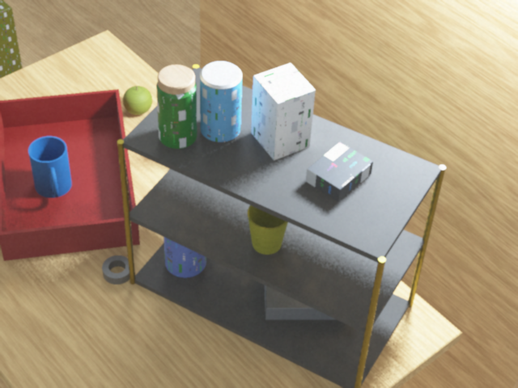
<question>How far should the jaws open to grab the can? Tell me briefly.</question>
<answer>0.06 metres, roughly.</answer>
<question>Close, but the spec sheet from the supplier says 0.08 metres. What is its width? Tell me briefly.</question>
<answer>0.08 metres wide.</answer>
